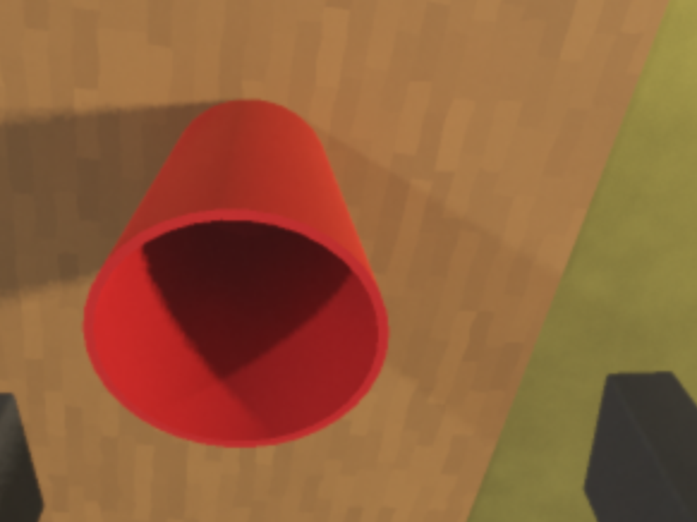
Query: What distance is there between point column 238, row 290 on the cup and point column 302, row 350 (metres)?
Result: Just about 0.043 meters.
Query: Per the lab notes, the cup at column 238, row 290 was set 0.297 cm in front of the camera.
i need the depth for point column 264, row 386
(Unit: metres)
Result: It's 0.262 meters away.
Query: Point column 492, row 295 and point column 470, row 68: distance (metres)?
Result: The distance is about 0.106 meters.
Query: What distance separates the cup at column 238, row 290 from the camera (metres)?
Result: That 0.297 cm doesn't fit this picture. I'd estimate 0.297 meters.
